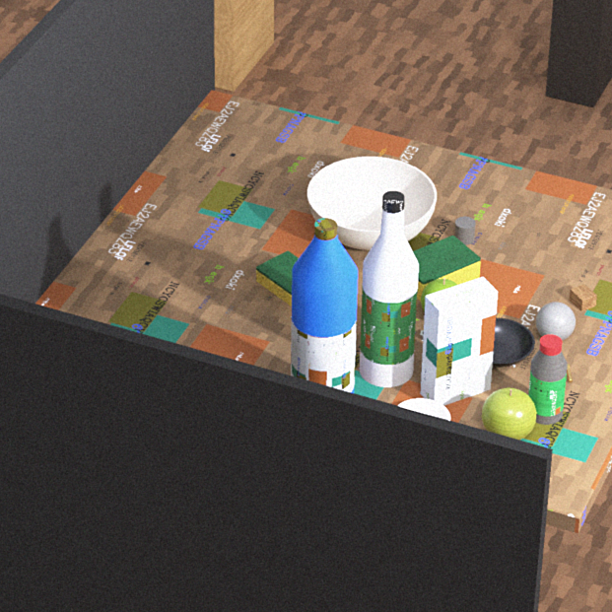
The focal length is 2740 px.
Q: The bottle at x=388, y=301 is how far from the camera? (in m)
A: About 3.74 m
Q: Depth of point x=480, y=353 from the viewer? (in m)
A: About 3.78 m
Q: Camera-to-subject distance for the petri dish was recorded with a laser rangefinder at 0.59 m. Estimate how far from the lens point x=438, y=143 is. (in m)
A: About 5.77 m
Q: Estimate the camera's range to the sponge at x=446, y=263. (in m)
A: About 4 m
